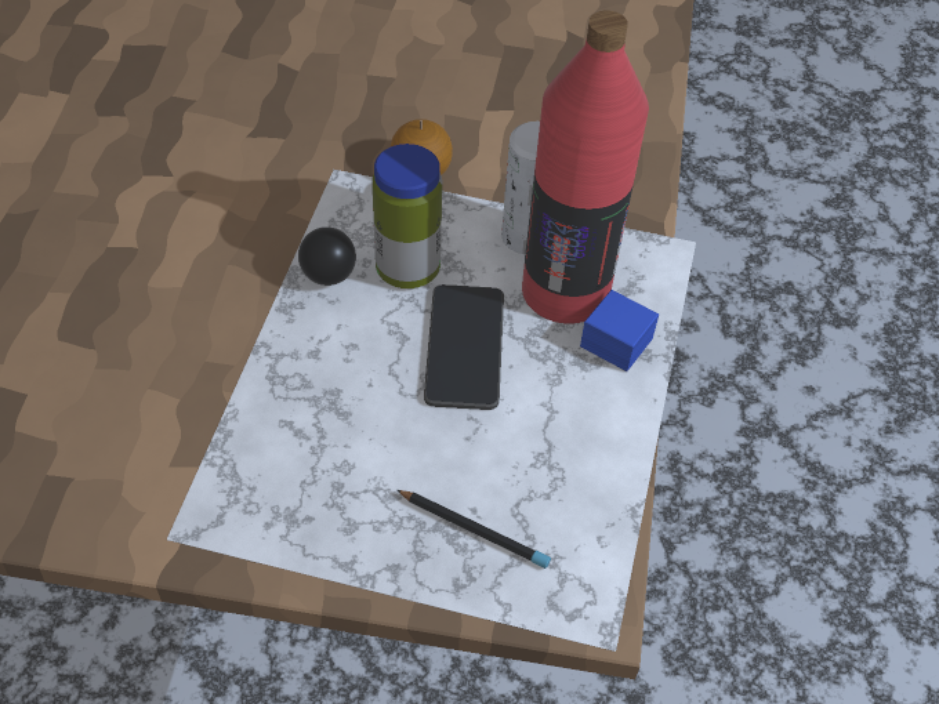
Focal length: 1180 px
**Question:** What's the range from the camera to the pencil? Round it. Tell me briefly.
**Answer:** Measured from the camera, the pencil is 100 centimeters away.

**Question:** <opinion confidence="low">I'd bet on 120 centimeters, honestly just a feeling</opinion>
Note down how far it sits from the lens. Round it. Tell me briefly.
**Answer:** The z-distance from the camera to the pencil is 100 centimeters.

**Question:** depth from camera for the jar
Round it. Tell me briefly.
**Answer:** The distance from the camera to the jar is 107 centimeters.

